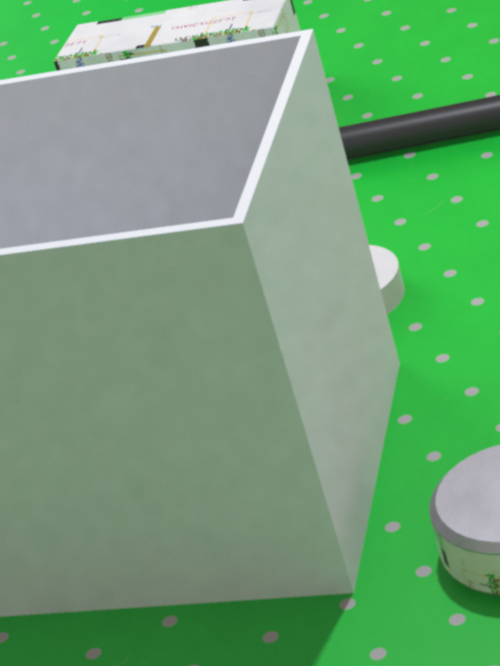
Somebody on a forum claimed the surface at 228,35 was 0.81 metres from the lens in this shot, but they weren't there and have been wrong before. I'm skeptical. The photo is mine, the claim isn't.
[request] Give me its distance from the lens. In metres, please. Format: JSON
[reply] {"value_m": 1.368}
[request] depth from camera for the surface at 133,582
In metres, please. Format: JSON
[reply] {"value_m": 0.929}
